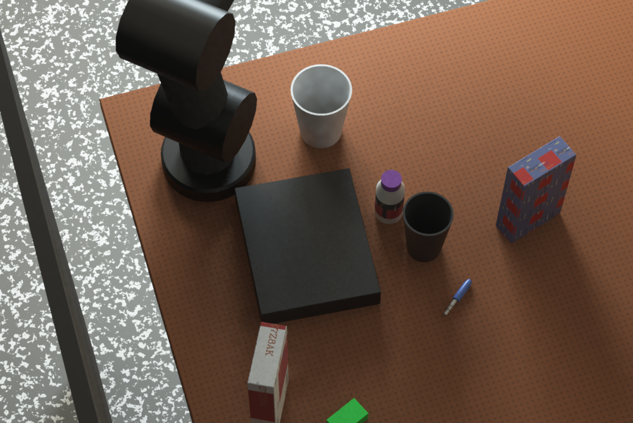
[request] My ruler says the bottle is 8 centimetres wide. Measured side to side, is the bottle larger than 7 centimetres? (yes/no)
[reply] yes
